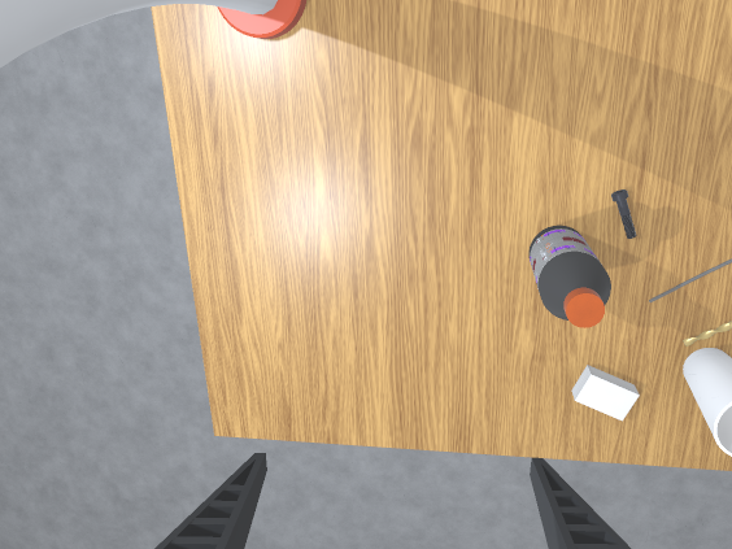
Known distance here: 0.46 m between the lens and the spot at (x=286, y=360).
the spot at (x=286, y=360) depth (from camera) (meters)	0.46
